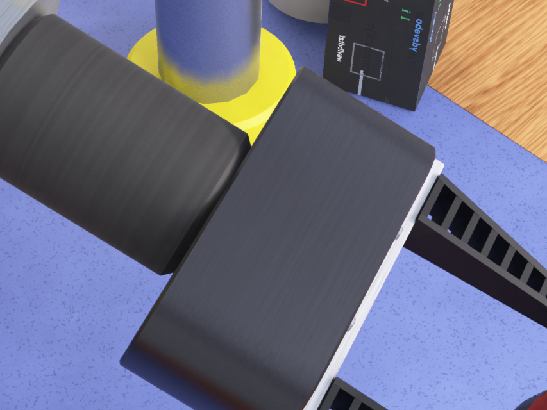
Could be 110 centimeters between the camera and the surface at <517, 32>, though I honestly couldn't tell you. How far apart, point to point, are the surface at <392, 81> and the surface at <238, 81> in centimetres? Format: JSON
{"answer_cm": 10.8}
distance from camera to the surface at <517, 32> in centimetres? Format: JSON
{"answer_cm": 83.2}
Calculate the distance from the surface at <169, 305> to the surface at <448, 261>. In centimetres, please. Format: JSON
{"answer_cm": 10.5}
